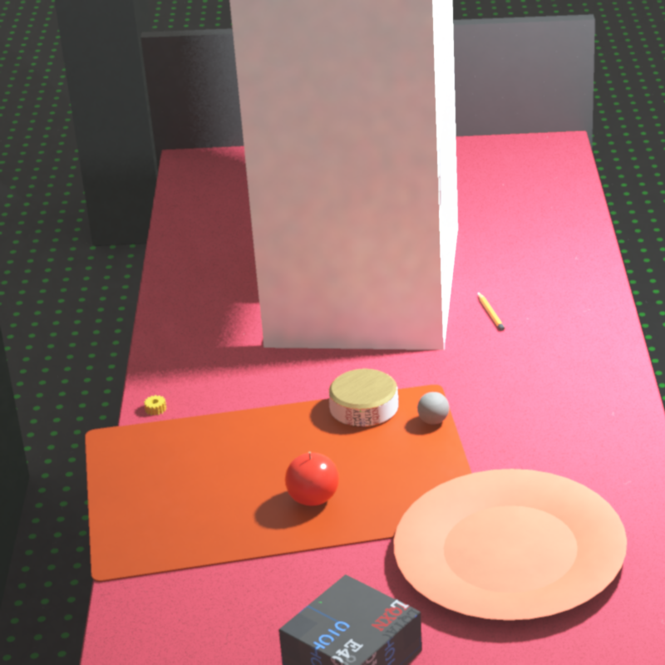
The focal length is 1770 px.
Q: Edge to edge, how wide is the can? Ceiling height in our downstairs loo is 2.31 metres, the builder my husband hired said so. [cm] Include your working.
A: Depth ≈ 218.3 cm
Endpoints: (329, 398), (396, 398)
Apparent span = 396 − 329 = 67 px
Physical span = depth × apparent span / focal length = 218.3 × 67 / 1770 = 8.3 cm
